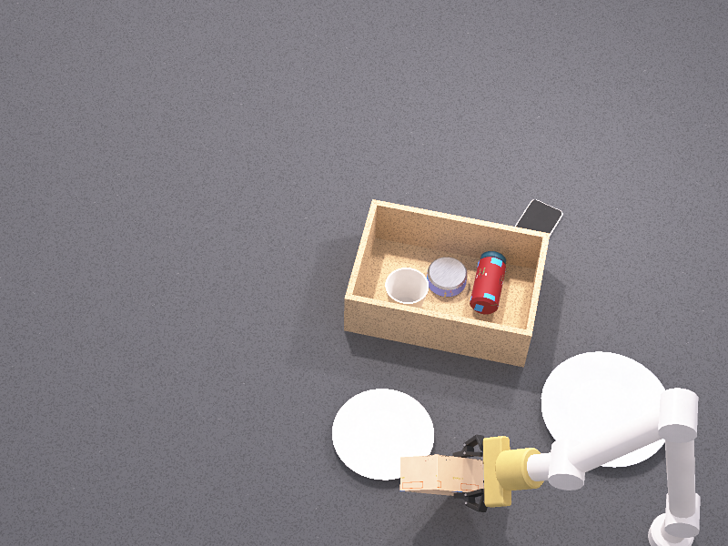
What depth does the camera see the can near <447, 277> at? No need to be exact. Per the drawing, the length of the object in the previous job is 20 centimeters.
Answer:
277 centimeters
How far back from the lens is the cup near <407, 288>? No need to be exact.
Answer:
275 centimeters
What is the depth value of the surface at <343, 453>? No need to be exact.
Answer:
255 centimeters
